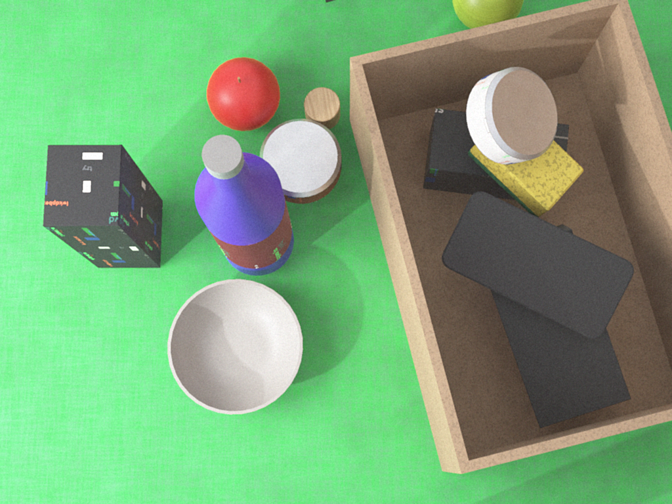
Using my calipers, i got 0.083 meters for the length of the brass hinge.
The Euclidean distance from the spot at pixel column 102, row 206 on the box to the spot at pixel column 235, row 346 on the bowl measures 0.234 meters.
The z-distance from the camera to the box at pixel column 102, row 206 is 0.846 meters.
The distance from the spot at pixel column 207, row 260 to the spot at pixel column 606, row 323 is 0.408 meters.
